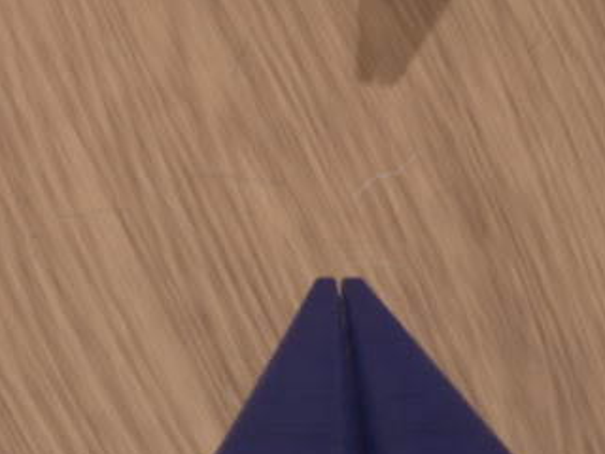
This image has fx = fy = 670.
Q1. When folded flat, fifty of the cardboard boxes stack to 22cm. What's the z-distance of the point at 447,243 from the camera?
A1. Approximately 14.2cm.

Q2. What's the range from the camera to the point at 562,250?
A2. Approximately 14cm.

